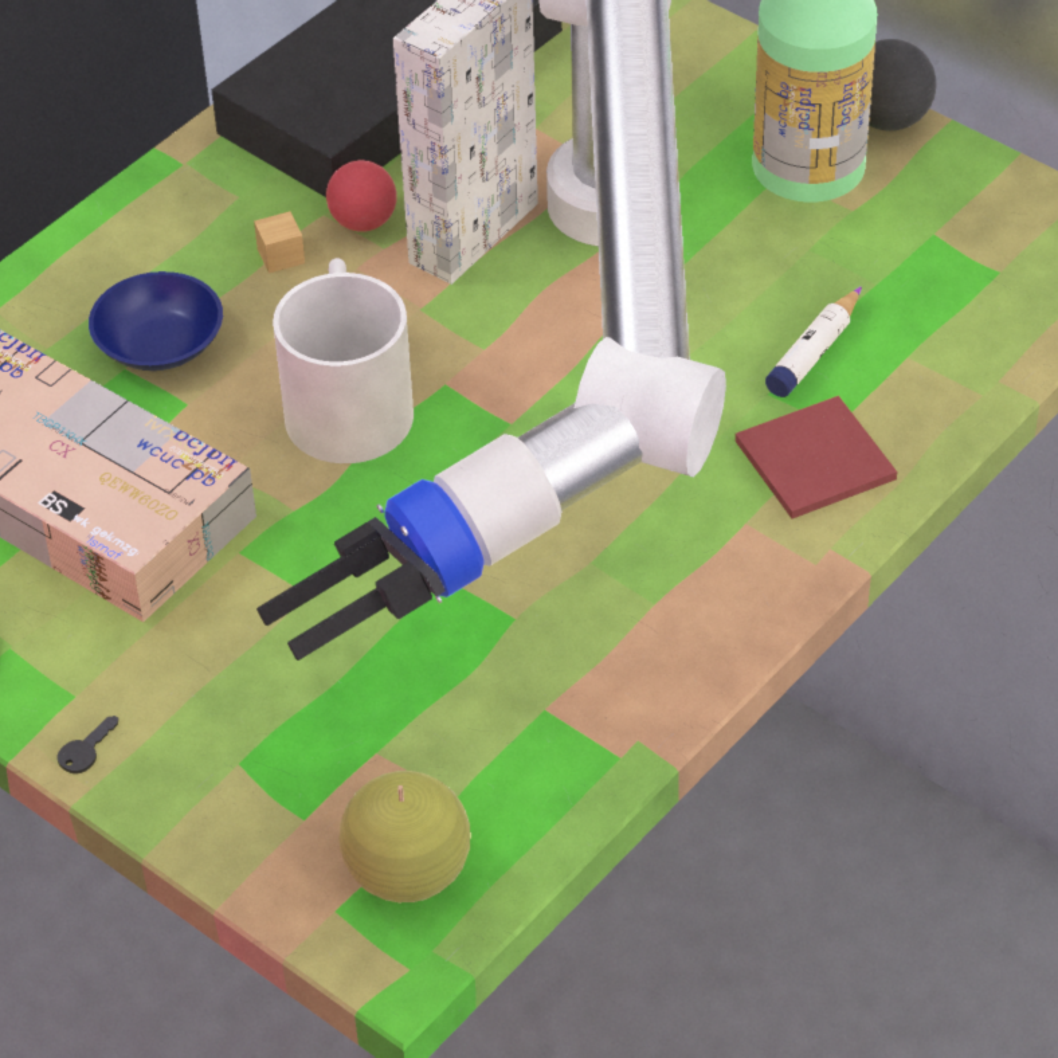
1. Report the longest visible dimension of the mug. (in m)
0.12 m
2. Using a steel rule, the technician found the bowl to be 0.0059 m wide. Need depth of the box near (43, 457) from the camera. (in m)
1.69 m
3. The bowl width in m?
I think there's been a mix-up: it looks like 0.08 m, not 0.0059 m.
